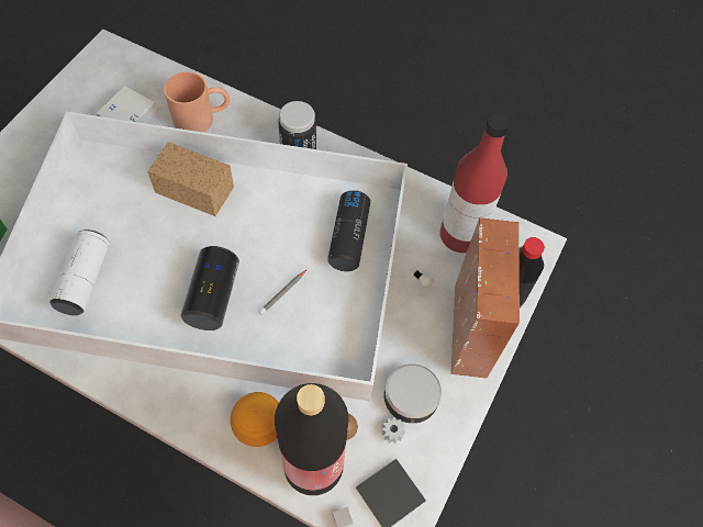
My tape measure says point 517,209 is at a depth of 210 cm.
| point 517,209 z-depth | 210 cm |
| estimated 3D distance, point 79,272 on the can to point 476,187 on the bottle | 63 cm |
